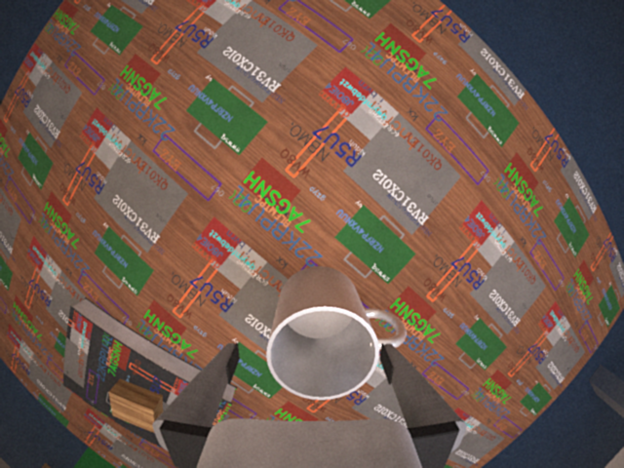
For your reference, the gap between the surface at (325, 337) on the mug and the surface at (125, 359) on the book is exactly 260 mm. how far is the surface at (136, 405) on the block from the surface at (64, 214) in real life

I get 268 mm.

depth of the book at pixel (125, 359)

320 mm.

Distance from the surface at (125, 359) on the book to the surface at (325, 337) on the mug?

Straight line: 260 mm.

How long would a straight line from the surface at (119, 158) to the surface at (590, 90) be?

I get 1925 mm.

